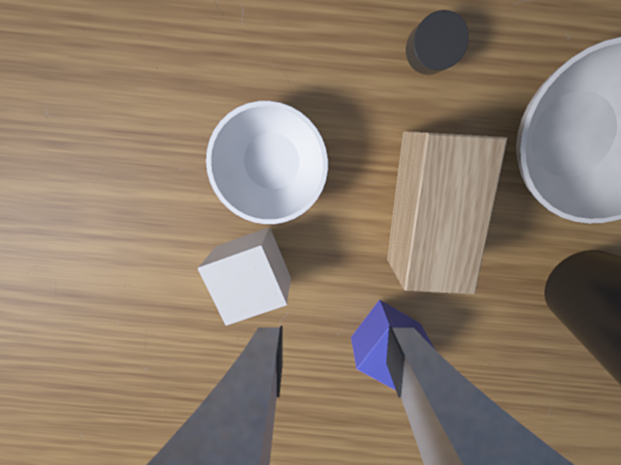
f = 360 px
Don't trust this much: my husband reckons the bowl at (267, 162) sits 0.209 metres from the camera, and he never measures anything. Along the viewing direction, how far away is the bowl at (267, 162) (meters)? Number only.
0.263

